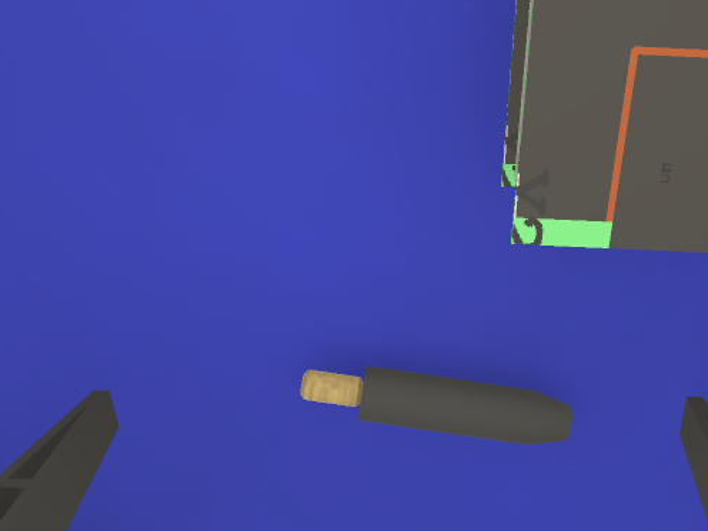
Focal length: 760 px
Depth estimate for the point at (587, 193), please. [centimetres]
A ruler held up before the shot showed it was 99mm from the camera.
9.9
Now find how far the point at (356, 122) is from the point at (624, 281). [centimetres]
5.5
